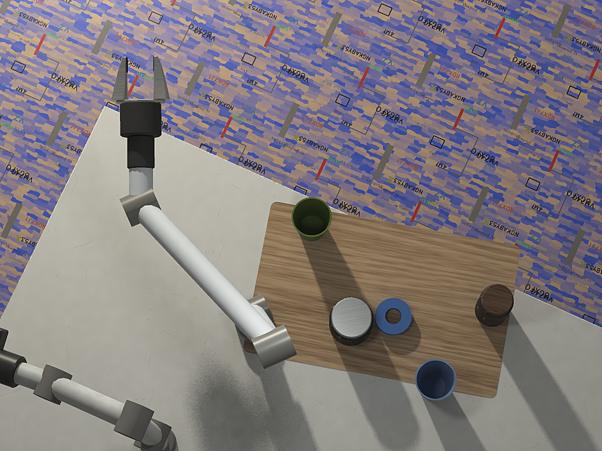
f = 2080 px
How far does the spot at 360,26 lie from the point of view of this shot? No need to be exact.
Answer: 494 cm.
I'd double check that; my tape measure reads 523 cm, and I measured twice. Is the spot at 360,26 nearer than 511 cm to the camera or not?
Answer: Nope.
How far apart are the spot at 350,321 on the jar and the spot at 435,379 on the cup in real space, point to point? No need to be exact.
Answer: 23 cm.
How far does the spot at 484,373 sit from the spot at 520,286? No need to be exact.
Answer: 83 cm.
